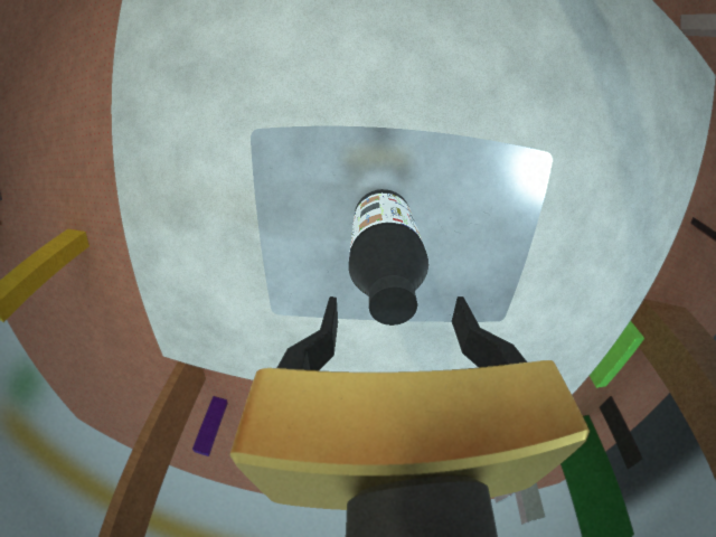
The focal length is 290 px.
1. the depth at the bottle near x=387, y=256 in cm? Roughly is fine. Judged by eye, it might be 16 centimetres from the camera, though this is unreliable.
19 centimetres
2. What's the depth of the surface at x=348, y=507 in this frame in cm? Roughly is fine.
7 centimetres
